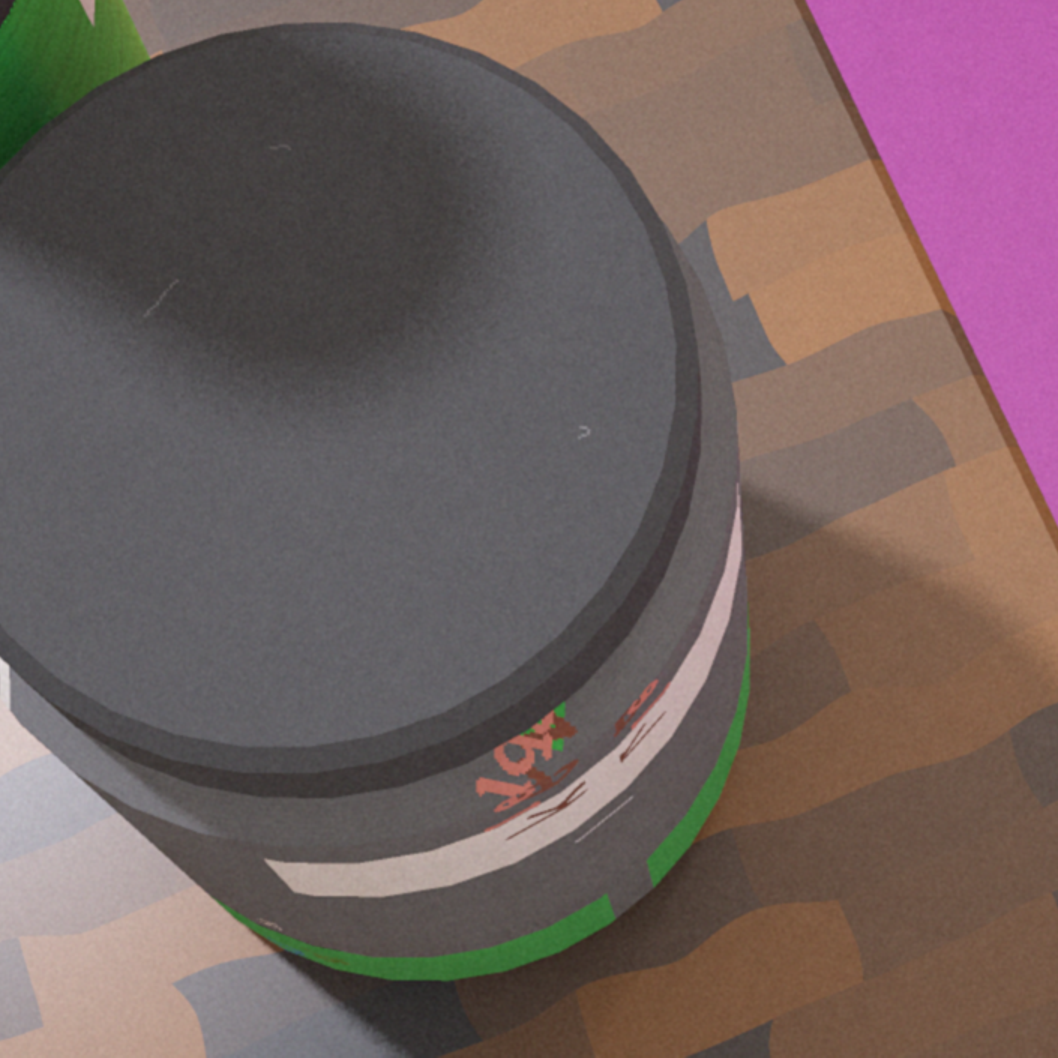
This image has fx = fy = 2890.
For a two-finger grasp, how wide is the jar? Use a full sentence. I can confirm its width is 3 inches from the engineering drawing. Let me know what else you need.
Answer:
The jar has a width of 3 inches.
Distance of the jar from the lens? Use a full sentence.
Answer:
The depth at the jar is 10.2 inches.
